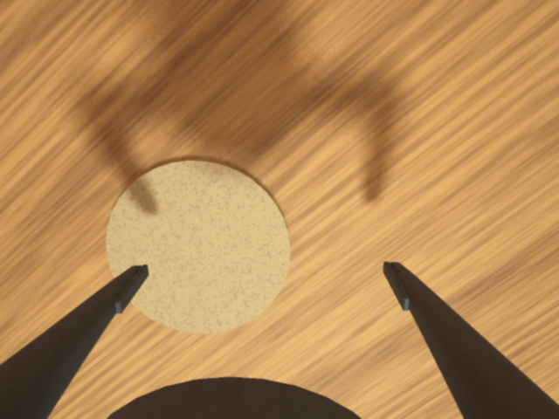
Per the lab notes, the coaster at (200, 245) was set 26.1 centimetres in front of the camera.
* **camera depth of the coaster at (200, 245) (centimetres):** 26.1
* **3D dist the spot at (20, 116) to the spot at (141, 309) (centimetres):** 15.1
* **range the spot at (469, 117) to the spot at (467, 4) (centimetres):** 6.6
